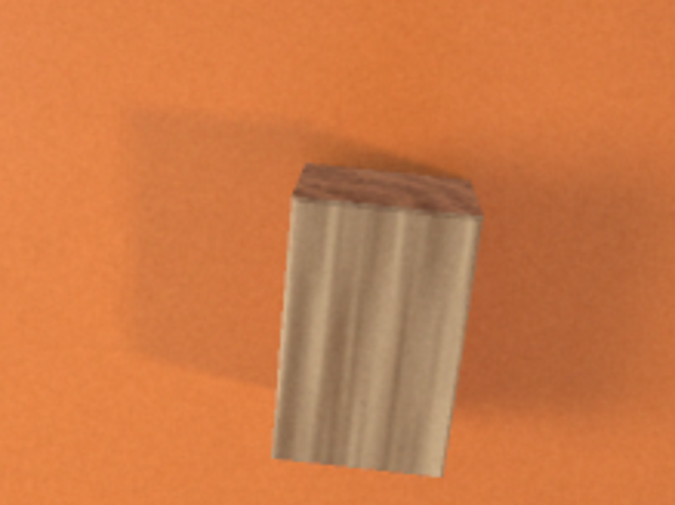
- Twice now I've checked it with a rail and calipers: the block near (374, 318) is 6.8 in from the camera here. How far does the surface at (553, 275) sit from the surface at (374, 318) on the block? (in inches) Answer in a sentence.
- As the crow flies, the surface at (374, 318) on the block to the surface at (553, 275) is 2 in.
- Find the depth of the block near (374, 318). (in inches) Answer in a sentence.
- The z-distance from the camera to the block near (374, 318) is 6.8 in.
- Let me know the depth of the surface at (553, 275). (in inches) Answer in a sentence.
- Relative to the camera, the surface at (553, 275) sits at a depth of 7.9 in.
